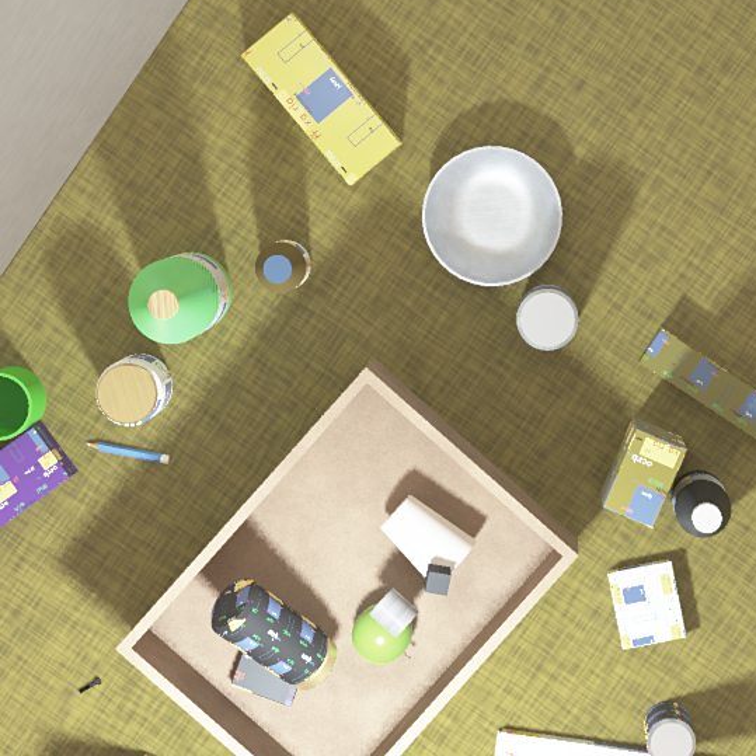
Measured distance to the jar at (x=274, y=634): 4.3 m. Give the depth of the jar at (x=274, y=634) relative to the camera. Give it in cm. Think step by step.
Depth ≈ 430.0 cm (your figure)
Answer: 430.0 cm
